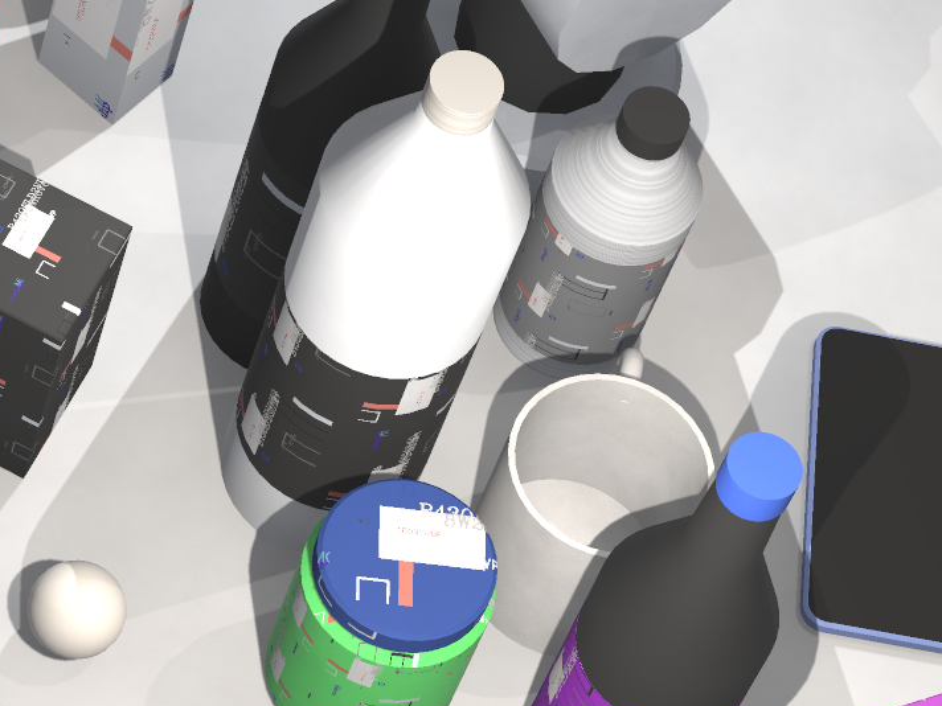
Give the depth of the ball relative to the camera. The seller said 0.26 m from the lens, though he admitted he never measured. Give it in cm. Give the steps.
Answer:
Actual size ≈ 4.2 cm
Opposite edges: (42, 644), (111, 575)
Size in pixels = √((111 − 42)² + (644 − 575)²) = 98 px
Focal length ≈ 4850 px
Depth = focal length × actual size ÷ size in pixels = 4850 × 4.2 ÷ 98 = 207.9 cm
